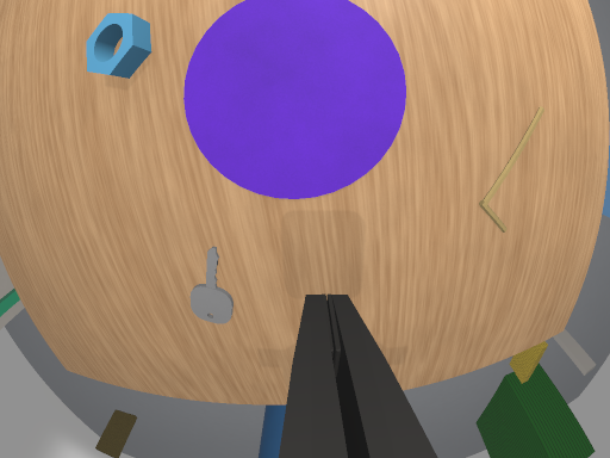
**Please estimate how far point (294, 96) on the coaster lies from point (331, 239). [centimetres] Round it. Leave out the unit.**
7

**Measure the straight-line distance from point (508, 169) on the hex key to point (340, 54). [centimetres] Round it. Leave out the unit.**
11

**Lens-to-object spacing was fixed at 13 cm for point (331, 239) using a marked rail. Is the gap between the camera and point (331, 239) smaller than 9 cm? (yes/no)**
no

